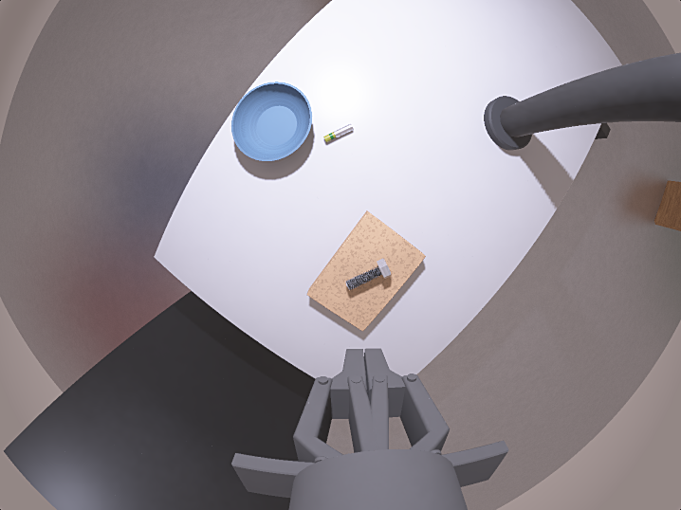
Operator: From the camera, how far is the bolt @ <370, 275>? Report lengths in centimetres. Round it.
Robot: 36 centimetres
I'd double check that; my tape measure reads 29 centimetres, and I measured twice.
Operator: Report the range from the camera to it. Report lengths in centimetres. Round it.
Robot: 29 centimetres
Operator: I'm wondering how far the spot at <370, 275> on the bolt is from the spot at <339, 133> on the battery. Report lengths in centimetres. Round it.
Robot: 17 centimetres
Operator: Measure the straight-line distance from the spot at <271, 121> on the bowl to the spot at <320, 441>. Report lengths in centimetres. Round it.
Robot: 32 centimetres
